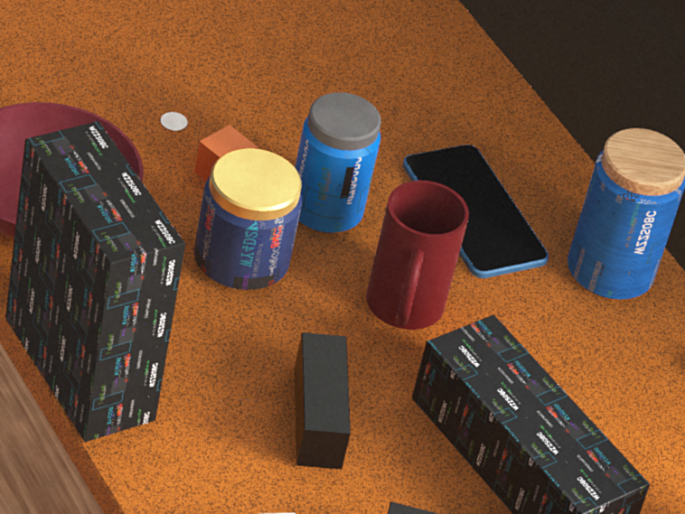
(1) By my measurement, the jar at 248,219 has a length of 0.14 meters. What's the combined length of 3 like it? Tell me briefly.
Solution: That comes to 0.42 meters.
